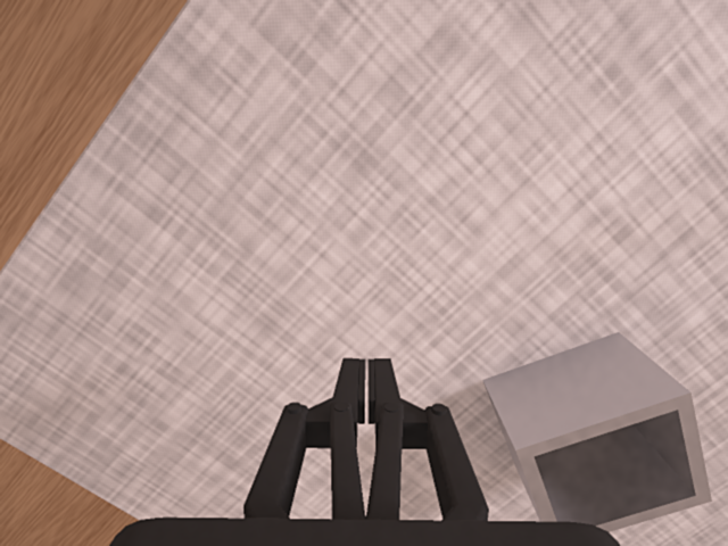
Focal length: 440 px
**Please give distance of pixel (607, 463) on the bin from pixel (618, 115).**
It's about 21.7 centimeters.

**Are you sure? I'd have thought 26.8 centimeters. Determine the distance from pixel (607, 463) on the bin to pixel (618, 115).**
approx 21.7 centimeters

